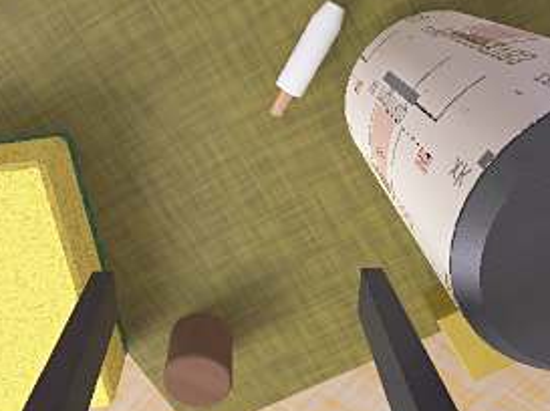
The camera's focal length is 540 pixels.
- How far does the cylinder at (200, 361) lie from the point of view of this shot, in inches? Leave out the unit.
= 9.1
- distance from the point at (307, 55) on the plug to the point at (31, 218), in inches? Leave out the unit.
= 4.6
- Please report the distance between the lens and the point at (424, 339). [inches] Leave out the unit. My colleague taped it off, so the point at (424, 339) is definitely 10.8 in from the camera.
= 10.8
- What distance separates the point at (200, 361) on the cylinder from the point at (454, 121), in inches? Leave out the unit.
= 6.1
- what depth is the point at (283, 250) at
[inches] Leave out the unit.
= 9.7
